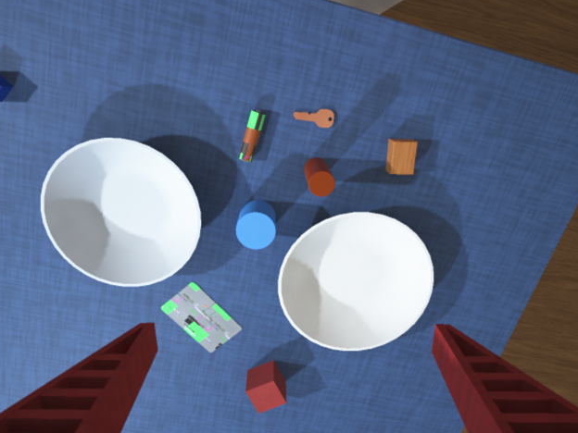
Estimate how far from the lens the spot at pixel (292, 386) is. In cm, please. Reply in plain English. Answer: Measured from the camera, the spot at pixel (292, 386) is 52.2 centimeters away.
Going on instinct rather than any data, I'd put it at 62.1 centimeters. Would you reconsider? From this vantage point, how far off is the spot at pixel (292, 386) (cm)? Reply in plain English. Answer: Measured from the camera, the spot at pixel (292, 386) is 52.2 centimeters away.
